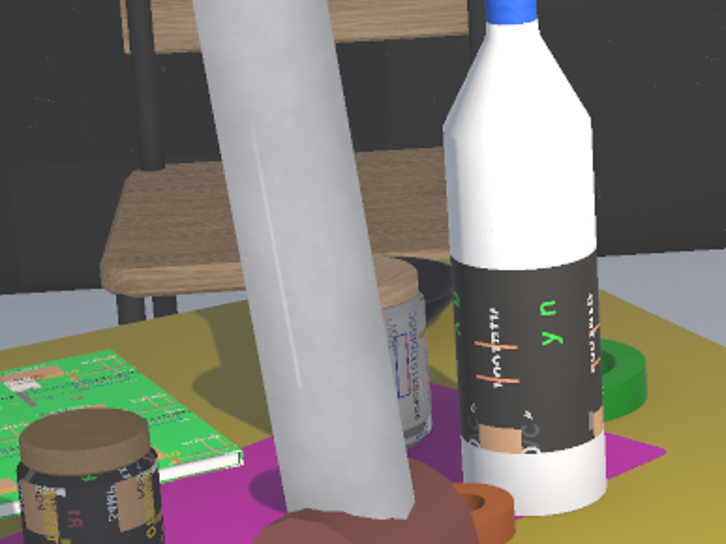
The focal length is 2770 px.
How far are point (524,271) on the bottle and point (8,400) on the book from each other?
0.45 meters
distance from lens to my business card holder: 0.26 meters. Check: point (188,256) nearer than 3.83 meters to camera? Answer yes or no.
Yes
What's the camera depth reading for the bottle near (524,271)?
1.62 meters
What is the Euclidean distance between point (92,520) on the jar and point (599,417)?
0.33 meters
